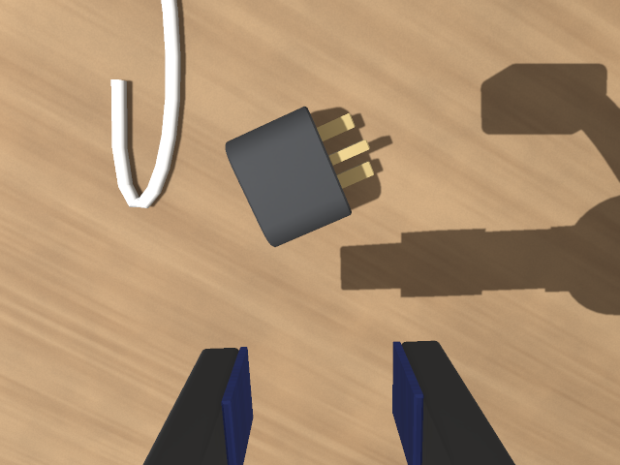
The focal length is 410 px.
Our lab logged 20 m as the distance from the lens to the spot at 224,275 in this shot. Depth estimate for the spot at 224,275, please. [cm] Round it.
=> That 20 m doesn't fit this picture. I'd estimate 20 centimeters.
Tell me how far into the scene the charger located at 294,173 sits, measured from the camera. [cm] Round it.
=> About 15 centimeters
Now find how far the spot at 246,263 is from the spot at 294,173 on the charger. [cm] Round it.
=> About 7 centimeters
